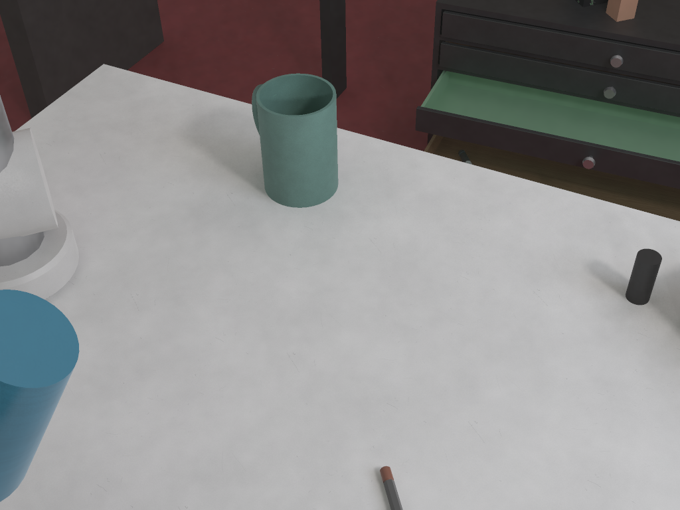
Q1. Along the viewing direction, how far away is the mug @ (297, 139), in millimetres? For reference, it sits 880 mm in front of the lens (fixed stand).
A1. 880 mm.

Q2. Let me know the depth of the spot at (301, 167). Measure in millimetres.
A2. 904 mm.

